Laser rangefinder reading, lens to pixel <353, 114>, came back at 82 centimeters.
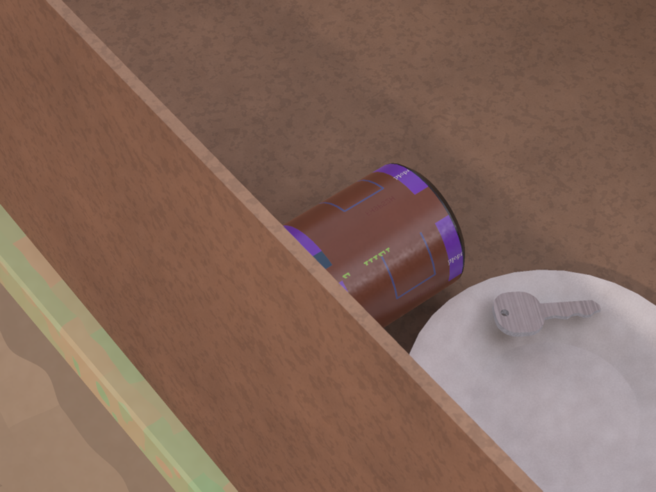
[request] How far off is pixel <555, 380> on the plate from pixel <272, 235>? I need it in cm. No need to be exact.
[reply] 27 centimeters
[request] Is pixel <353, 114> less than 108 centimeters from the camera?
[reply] yes
